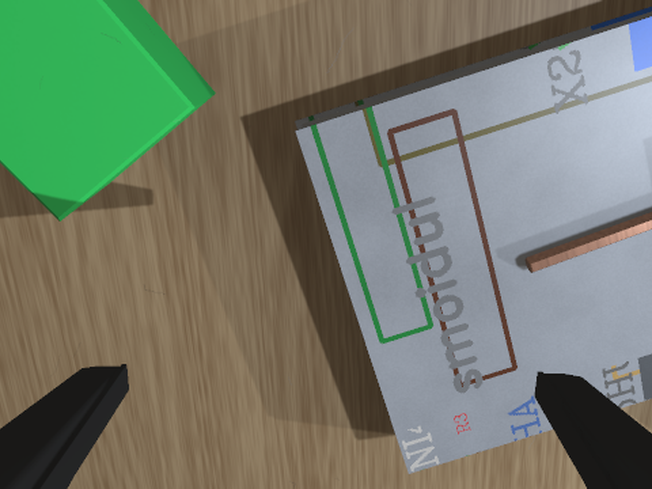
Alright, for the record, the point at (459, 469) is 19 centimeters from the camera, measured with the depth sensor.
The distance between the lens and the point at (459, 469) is 19 centimeters.
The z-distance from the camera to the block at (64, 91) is 11 centimeters.
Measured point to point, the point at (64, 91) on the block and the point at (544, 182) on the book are 11 centimeters apart.
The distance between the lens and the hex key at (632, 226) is 14 centimeters.
